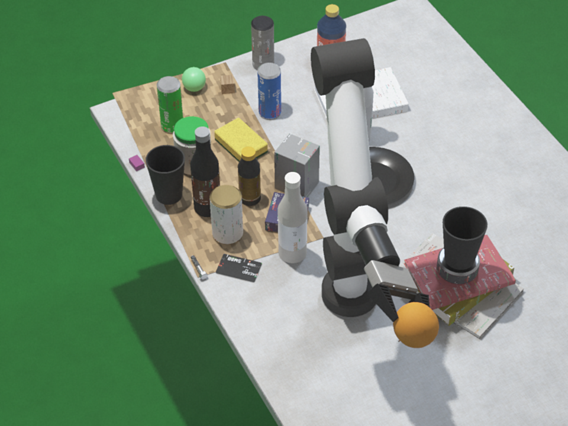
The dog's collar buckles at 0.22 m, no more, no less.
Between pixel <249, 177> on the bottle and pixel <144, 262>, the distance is 0.99 m.
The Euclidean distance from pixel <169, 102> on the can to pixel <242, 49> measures 1.39 m.
